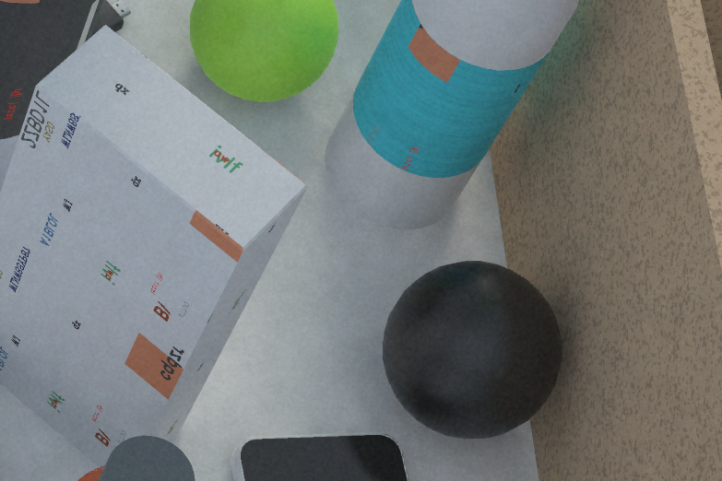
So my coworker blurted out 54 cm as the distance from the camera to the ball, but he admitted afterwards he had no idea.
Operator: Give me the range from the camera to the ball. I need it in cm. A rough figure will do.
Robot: Its depth is about 91 cm.
